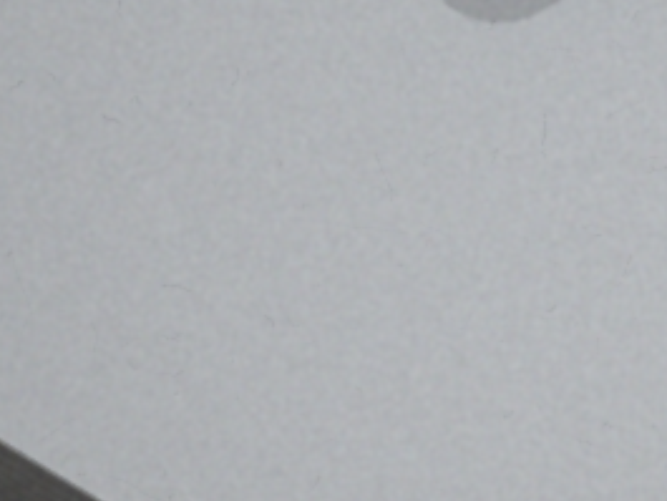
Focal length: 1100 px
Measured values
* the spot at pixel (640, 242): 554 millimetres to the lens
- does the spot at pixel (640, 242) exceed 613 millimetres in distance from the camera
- No.
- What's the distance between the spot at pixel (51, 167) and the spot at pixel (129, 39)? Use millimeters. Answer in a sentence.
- Taking depth into account, the spot at pixel (51, 167) and the spot at pixel (129, 39) are 71 millimetres apart.
